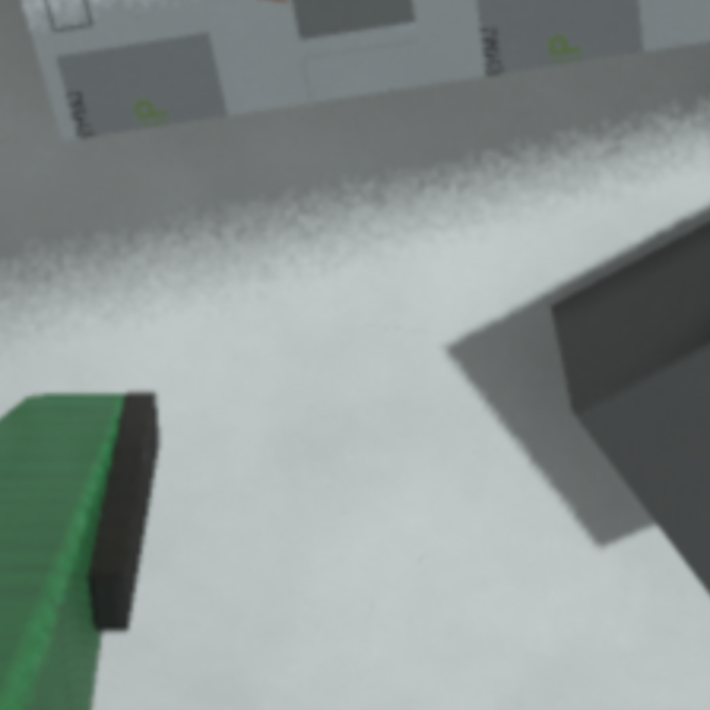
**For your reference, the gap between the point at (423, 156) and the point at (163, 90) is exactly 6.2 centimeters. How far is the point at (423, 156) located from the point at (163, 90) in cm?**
6.2

